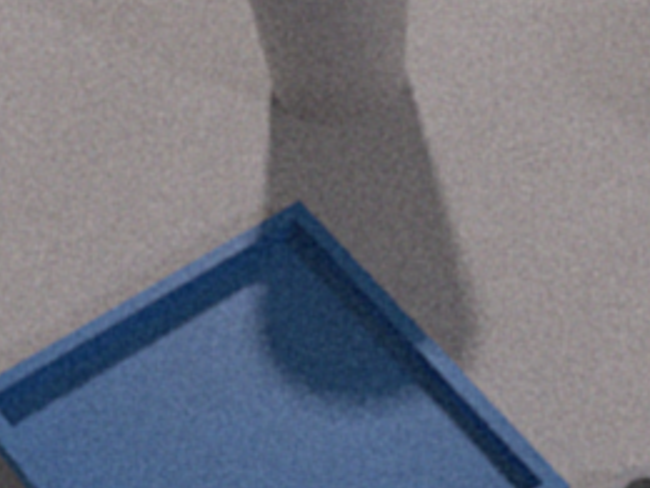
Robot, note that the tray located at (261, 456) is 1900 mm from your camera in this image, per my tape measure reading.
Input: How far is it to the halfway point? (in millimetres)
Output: 950
